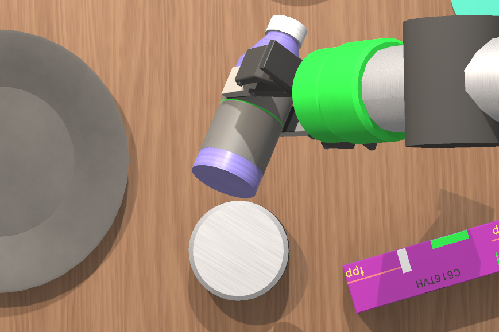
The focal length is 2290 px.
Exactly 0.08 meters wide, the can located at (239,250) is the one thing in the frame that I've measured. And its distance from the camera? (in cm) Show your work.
True span ≈ 8.0 cm, as given
Opposite edges: (194, 228), (283, 272)
Span in pixels = sqrt((283 - 194)^2 + (272 - 228)^2) = 99 px
Depth = focal length * true span / span in pixels = 2290 * 8.0 / 99 = 185.1 cm
